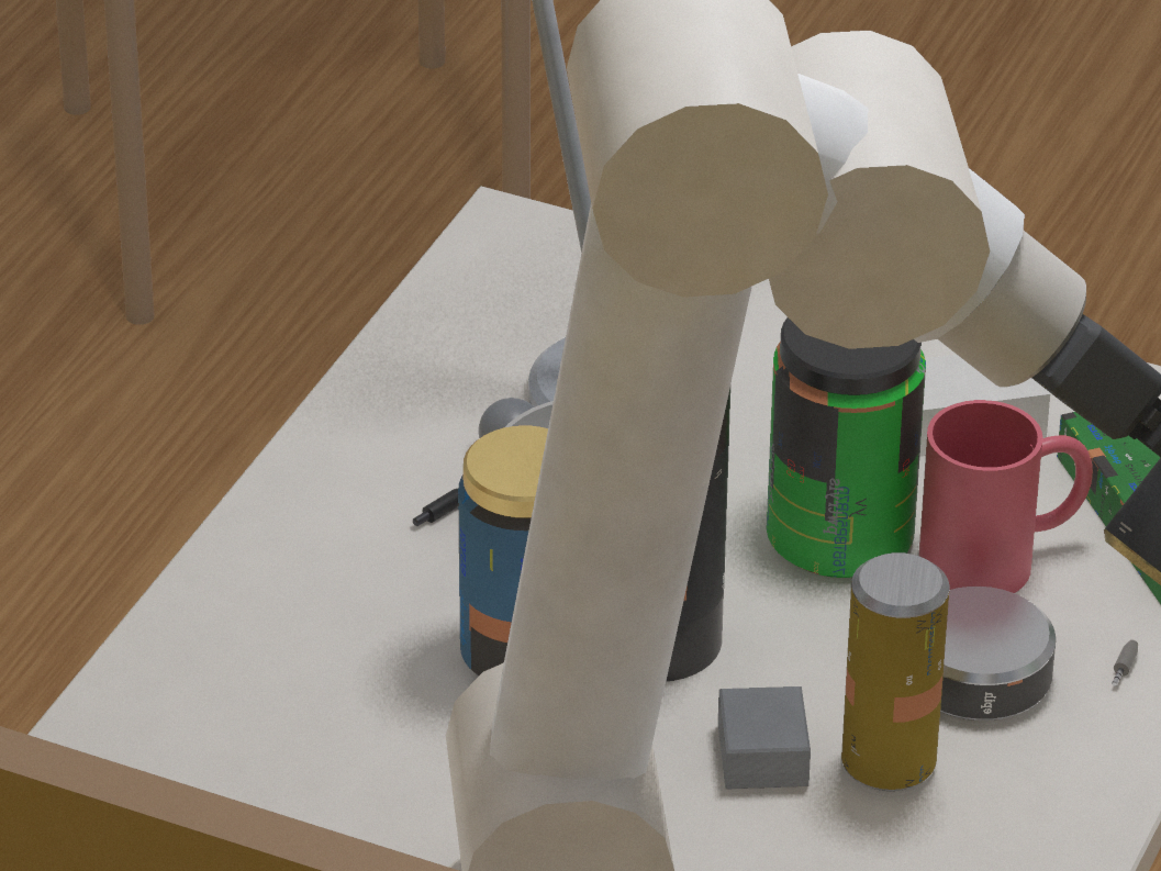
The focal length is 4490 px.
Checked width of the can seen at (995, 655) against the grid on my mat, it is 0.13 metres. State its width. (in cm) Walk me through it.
Actual size = 13.0 cm (given)
No estimate is needed, so the answer is 13.0 cm.
